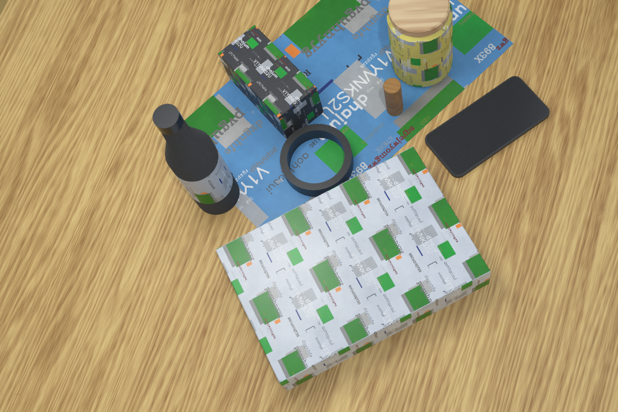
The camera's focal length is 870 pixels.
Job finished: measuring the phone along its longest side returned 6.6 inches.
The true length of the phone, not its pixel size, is 6.6 inches.
